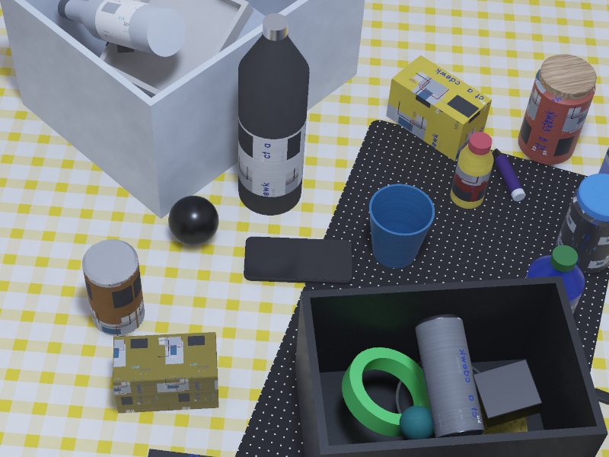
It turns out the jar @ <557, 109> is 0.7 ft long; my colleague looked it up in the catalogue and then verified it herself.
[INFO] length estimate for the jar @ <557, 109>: 0.7 ft
